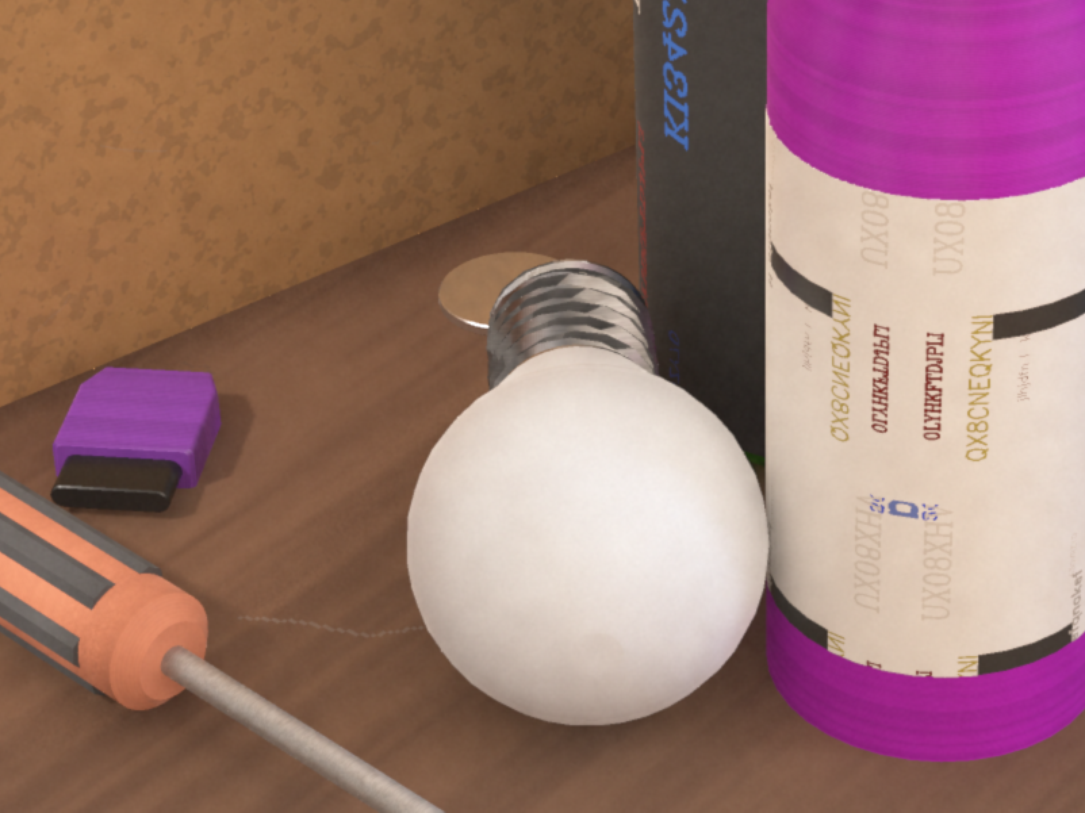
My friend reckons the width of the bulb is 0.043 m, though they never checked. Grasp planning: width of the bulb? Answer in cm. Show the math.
Distance ≈ 45.9 cm
Edges: (418, 605), (712, 413)
Size in the image = √((712 - 418)² + (605 - 413)²) = 351 px
Focal length ≈ 3340 px
Physical size = distance · size in the image / focal length = 45.9 · 351 / 3340 = 4.8 cm
